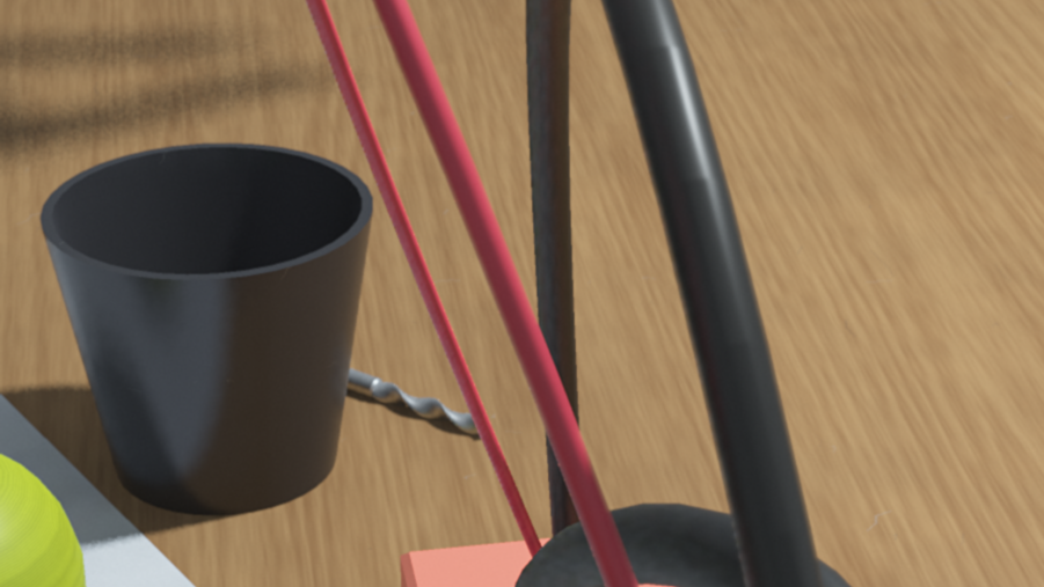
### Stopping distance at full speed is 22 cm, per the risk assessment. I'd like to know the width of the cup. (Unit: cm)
7.7

